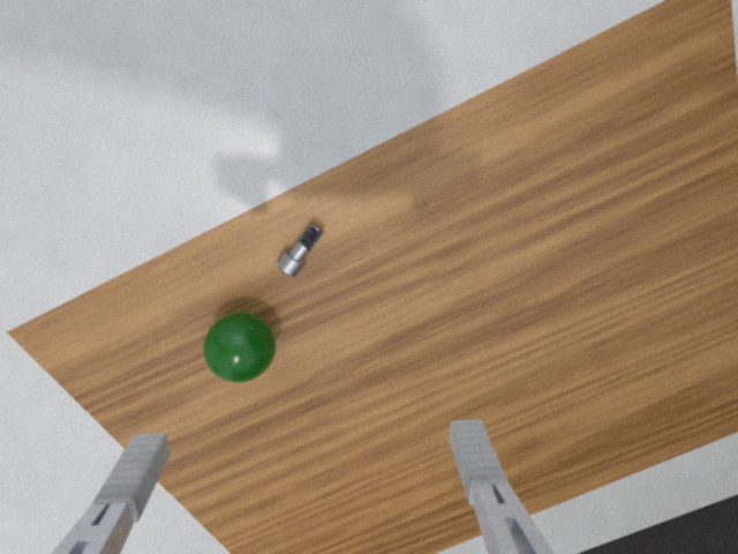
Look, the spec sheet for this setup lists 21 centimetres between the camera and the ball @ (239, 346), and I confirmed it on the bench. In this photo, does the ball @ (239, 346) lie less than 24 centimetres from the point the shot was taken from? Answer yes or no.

Yes.

